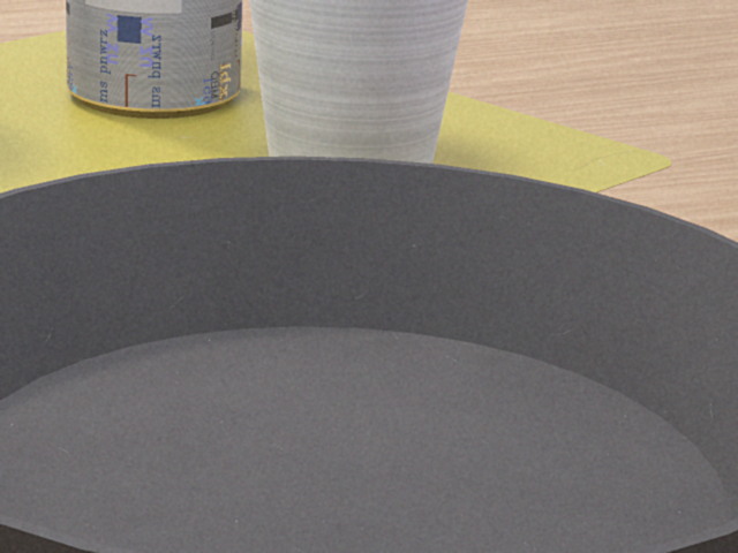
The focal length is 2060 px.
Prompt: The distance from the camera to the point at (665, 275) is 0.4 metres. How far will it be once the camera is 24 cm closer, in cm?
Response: 16 cm

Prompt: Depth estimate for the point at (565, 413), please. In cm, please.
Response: 38.9 cm

